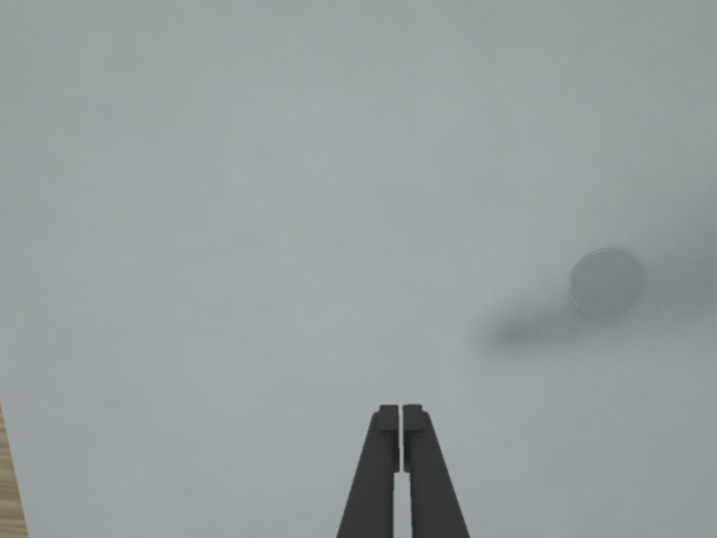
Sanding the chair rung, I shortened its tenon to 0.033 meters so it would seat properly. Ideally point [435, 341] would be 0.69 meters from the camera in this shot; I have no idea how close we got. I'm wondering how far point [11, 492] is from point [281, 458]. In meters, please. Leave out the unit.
0.117

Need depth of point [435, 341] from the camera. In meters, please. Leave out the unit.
0.224

